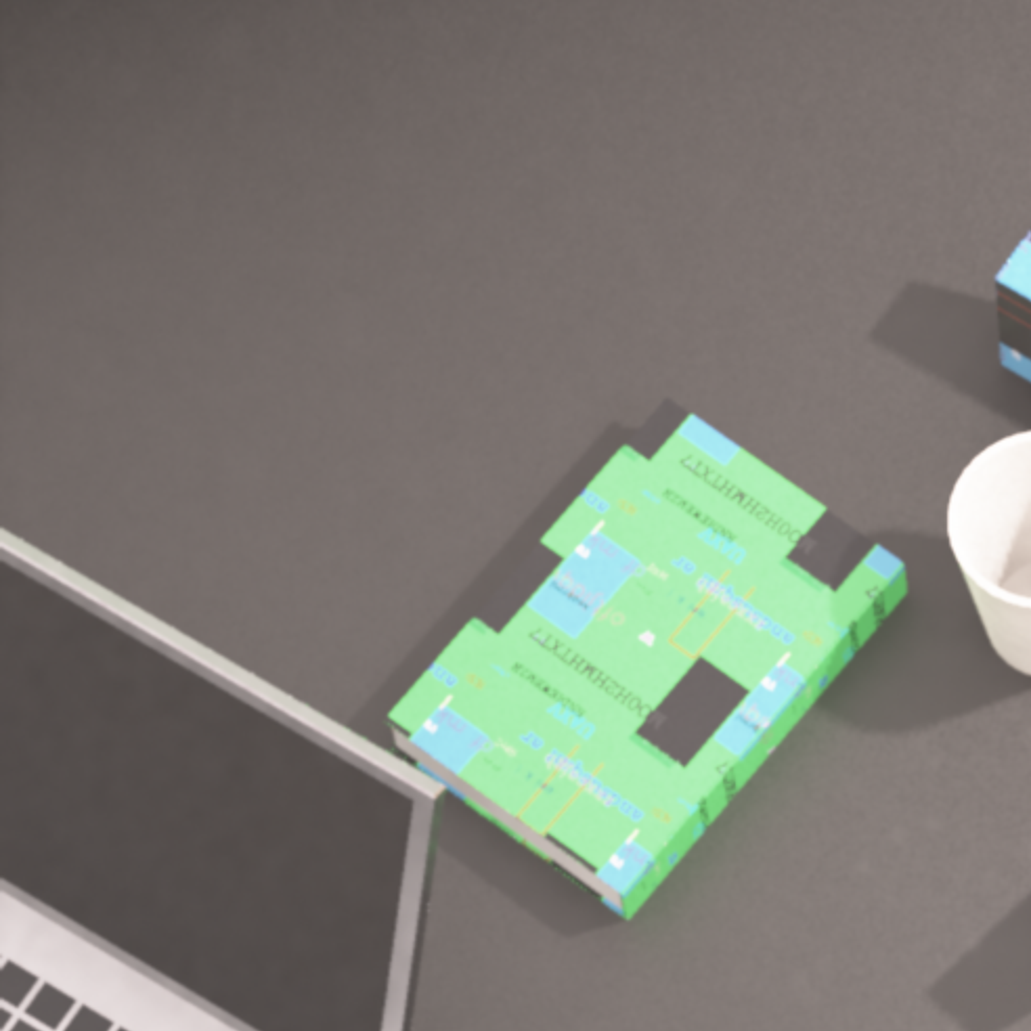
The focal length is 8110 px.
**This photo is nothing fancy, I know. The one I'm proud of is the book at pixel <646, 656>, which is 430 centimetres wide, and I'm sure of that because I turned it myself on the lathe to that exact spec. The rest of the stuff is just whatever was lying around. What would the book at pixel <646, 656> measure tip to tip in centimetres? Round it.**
approx. 19 centimetres

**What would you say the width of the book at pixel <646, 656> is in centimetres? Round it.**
Roughly 13 centimetres. The 430 centimetres figure must have the wrong number or unit.

